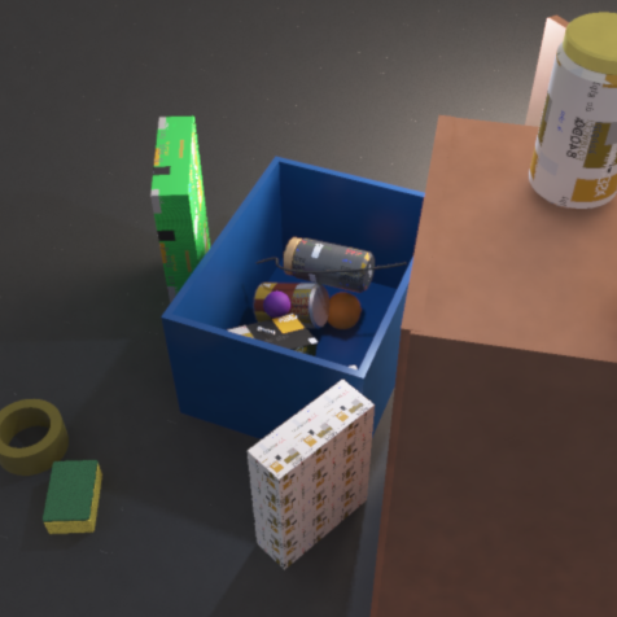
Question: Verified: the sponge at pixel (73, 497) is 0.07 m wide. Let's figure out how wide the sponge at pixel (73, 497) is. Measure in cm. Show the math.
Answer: Actual size ≈ 7.0 cm (as stated)
So the width is 7.0 cm.
